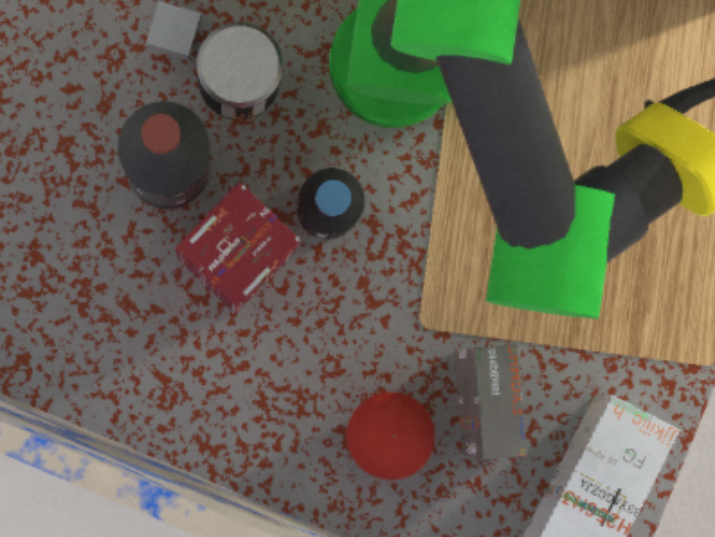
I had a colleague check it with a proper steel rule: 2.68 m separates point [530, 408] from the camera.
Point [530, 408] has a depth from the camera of 2.68 m.
